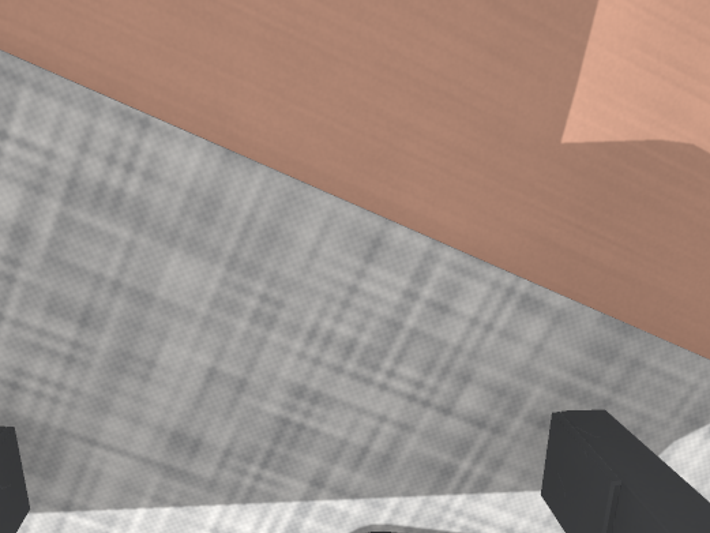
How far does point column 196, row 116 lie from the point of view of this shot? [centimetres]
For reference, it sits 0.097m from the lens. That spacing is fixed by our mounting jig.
9.7cm

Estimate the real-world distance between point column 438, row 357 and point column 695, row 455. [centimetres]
6.4cm

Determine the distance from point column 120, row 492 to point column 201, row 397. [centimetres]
3cm

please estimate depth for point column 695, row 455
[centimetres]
13.5cm

